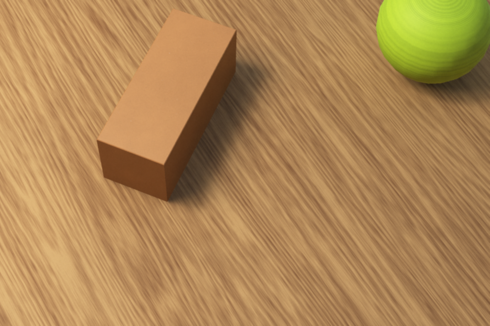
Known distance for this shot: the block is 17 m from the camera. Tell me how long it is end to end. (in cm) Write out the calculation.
17 m can't be right, so I'll go by the picture.
Distance from the camera ≈ 64.0 cm
Edges: (124, 185), (210, 20)
Span in the image = √((210 - 124)² + (185 - 20)²) = 186 px
Focal length ≈ 1020 px
Actual span = distance from the camera × span in the image / focal length = 64.0 × 186 / 1020 = 11.7 cm
